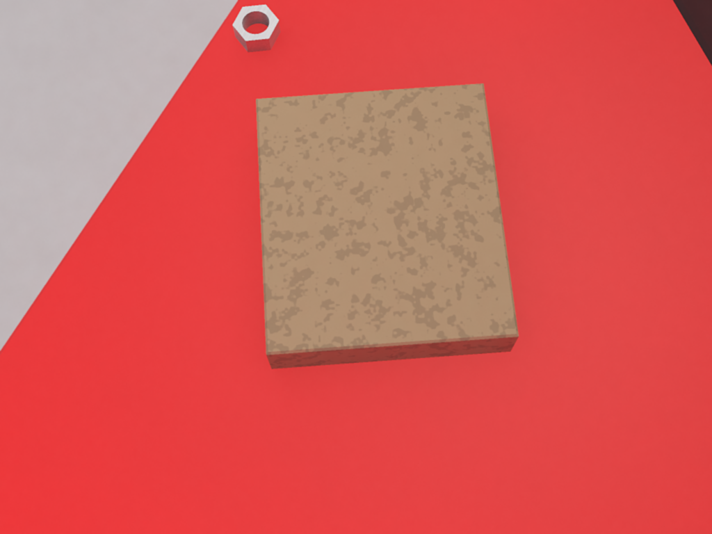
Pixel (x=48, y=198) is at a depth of 137 cm.
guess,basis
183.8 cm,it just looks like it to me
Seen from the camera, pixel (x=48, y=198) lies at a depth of 137 cm.
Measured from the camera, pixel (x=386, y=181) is 33.5 cm away.
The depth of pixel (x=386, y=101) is 34.7 cm.
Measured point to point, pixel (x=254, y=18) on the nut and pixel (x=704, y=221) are 19.3 cm apart.
